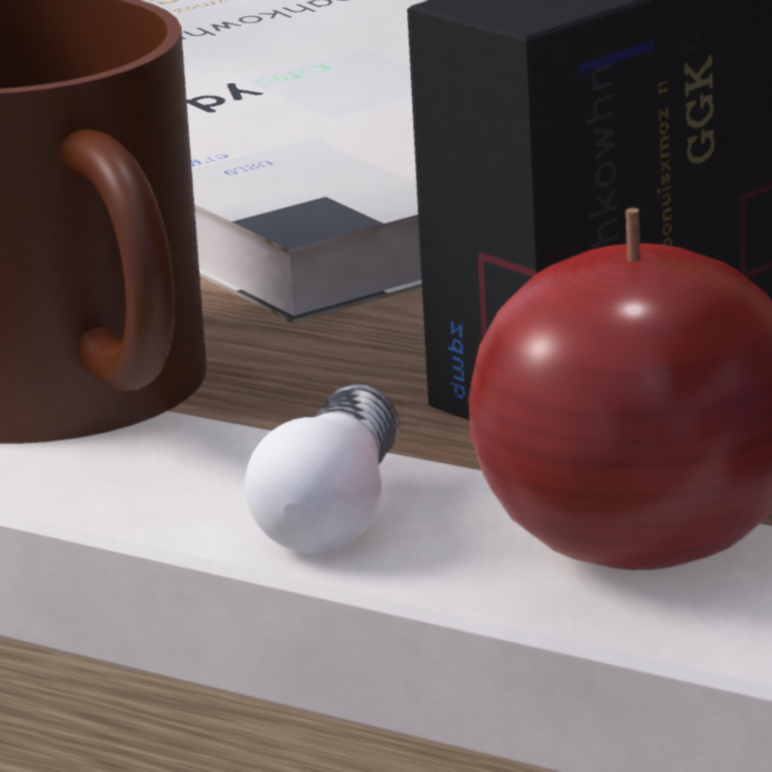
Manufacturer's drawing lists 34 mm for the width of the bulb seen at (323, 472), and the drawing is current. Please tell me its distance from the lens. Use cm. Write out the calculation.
Physical span ≈ 3.4 cm (from the question)
Endpoints: (256, 447), (381, 482)
Apparent span = √((381 − 256)² + (482 − 447)²) = 130 px
Focal length ≈ 4390 px
Depth = focal length × physical span / apparent span = 4390 × 3.4 / 130 = 114.8 cm
